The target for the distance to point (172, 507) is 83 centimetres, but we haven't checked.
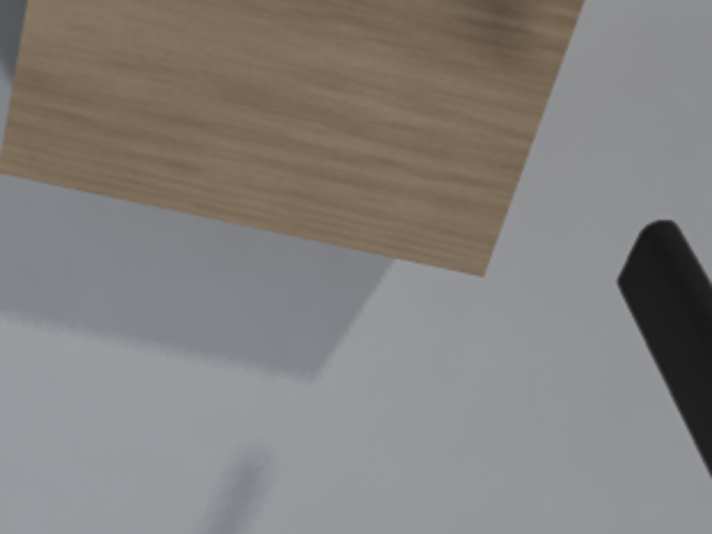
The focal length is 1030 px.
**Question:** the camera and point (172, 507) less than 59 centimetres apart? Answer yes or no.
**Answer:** Yes.

